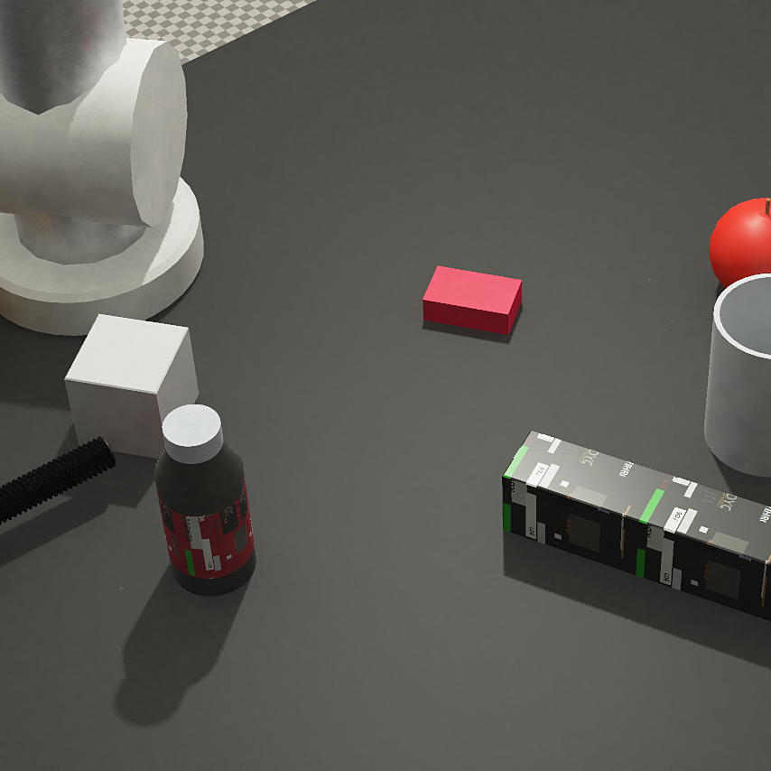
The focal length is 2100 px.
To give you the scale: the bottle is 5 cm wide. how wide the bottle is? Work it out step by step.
Actual size = 5.0 cm (as stated)
There's nothing to calculate: the width is 5.0 cm.
